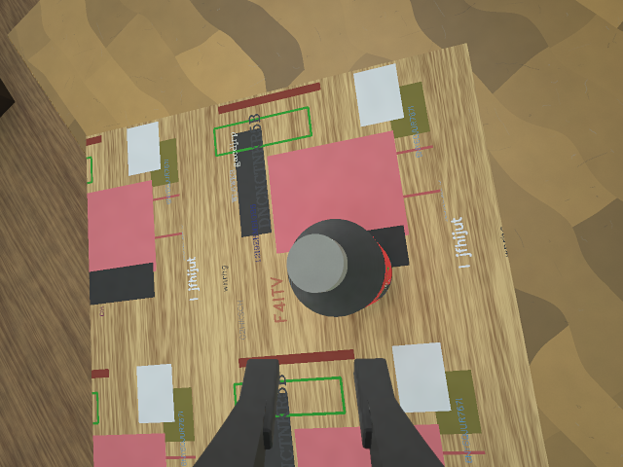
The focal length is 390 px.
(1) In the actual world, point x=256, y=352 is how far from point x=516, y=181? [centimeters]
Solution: 28.4 cm
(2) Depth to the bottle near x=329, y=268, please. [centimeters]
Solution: 19.5 cm
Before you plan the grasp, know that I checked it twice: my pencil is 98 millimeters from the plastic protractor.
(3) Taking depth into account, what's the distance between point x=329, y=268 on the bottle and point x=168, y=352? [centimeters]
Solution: 27.7 cm
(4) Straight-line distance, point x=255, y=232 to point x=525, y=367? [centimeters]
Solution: 26.7 cm
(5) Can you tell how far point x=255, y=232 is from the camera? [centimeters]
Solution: 39.1 cm
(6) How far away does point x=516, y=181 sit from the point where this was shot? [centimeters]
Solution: 33.7 cm
